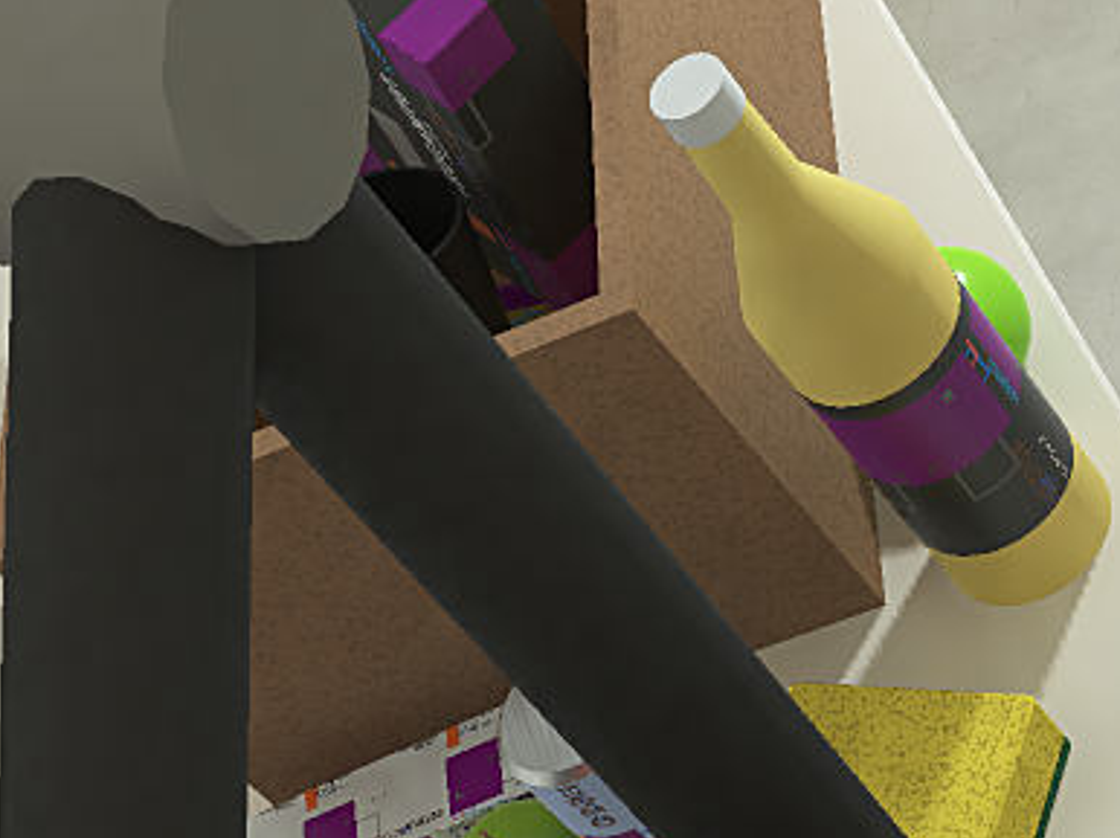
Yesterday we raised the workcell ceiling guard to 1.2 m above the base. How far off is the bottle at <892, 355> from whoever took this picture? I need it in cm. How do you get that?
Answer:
True size ~ 7.2 cm
Opposite edges: (795, 384), (945, 264)
Apparent size = sqrt((945 - 795)**2 + (384 - 264)**2) = 192 px
Focal length ~ 3440 px
Distance = focal length * true size / apparent size = 3440 * 7.2 / 192 = 129.0 cm
